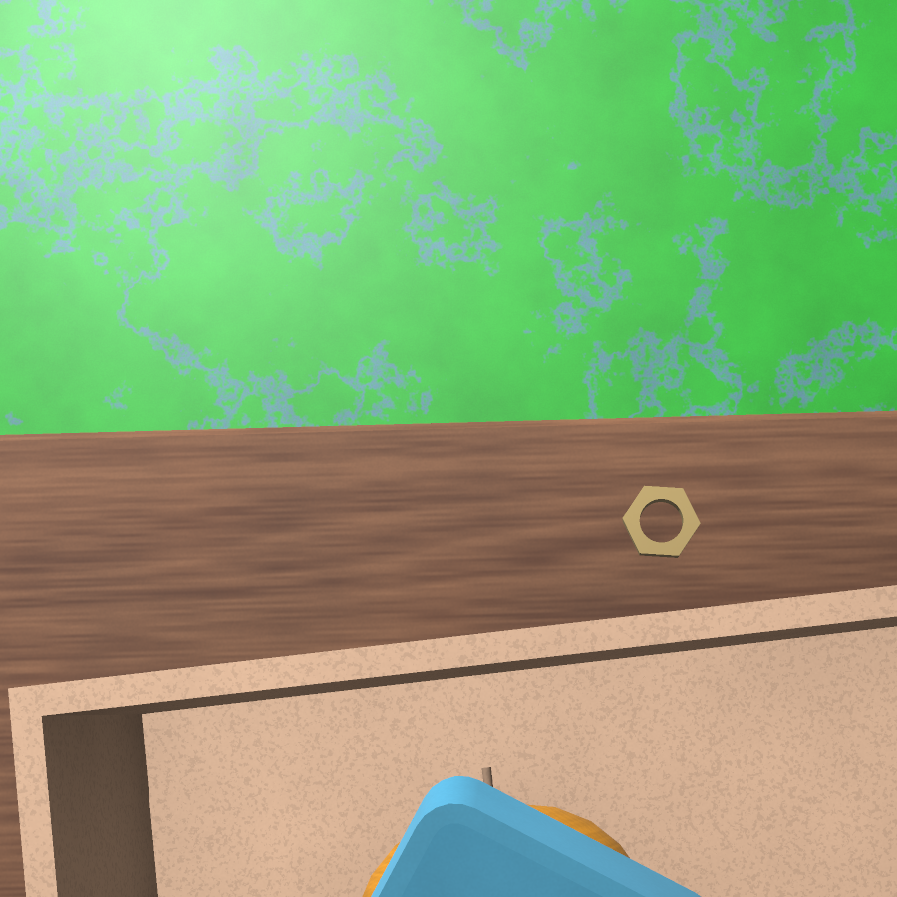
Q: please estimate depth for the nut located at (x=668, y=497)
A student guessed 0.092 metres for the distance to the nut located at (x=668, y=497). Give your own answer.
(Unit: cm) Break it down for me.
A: True size: about 1.9 cm
Edge pixels: (633, 503), (689, 540)
Apparent size = sqrt((689 - 633)^2 + (540 - 503)^2) = 67 px
Focal length: about 2320 px
Distance from the camera = focal length * true size / apparent size = 2320 * 1.9 / 67 = 65.8 cm
